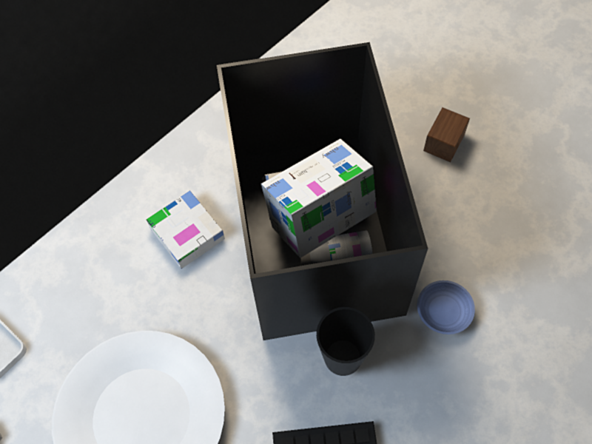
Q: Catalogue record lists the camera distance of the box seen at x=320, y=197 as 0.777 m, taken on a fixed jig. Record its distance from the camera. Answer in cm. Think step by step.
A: Depth = 77.7 cm (given)
So the depth is 77.7 cm.
